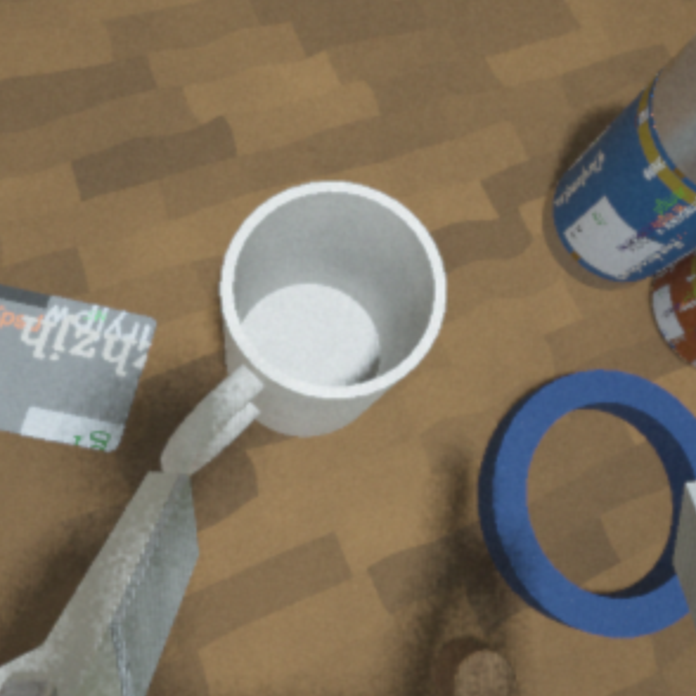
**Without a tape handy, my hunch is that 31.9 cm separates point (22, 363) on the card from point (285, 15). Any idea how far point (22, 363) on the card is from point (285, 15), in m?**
0.196 m

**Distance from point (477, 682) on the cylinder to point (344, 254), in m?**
0.16 m

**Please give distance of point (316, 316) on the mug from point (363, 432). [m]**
0.053 m

